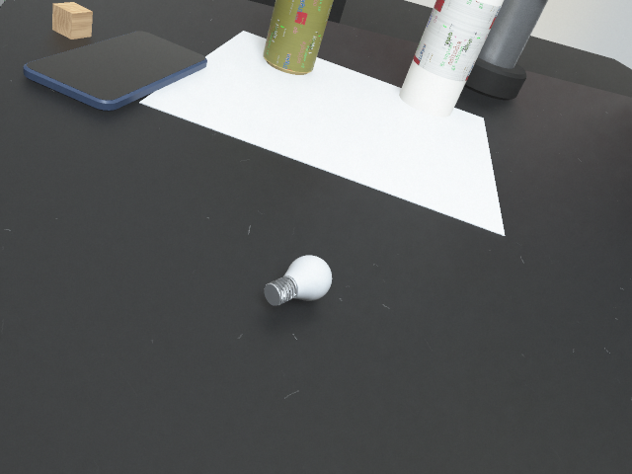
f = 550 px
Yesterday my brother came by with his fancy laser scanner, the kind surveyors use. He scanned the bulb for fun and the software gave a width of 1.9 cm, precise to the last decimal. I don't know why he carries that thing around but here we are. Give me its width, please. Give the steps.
Physical size = 1.9 cm (given)
So the width is 1.9 cm.
